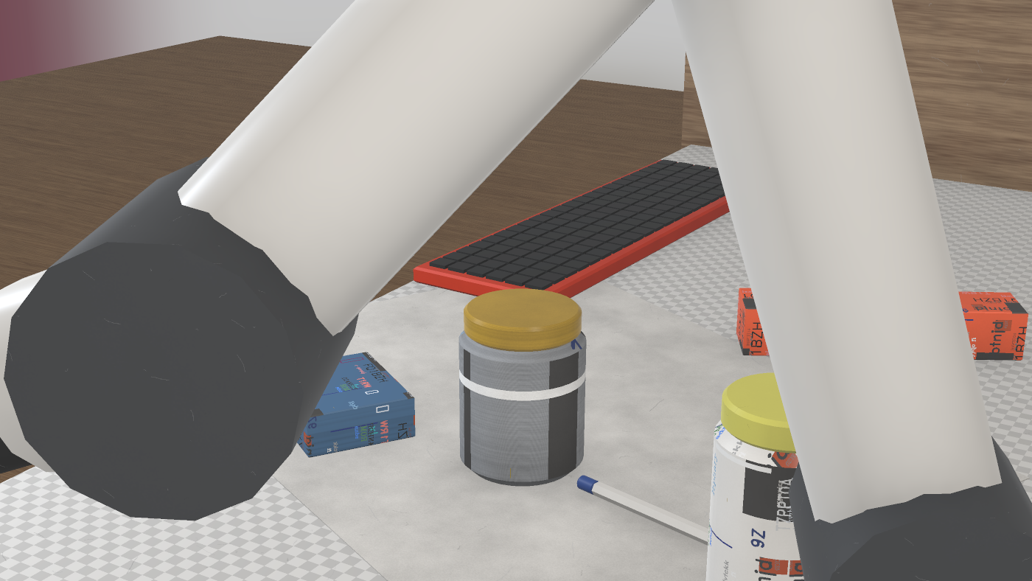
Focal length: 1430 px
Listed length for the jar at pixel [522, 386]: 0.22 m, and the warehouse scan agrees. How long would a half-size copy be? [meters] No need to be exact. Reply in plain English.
Going by the figure you gave, it's 0.11 m.
